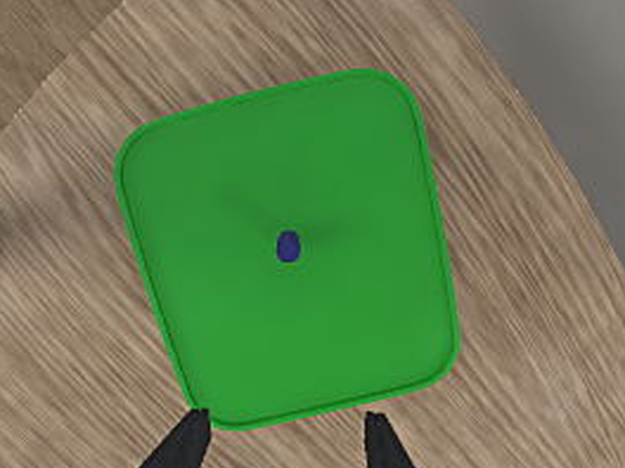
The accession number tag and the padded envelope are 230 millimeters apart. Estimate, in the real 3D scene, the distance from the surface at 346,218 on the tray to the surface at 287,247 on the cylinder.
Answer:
Roughly 72 millimeters
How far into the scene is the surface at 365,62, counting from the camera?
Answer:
Roughly 415 millimeters
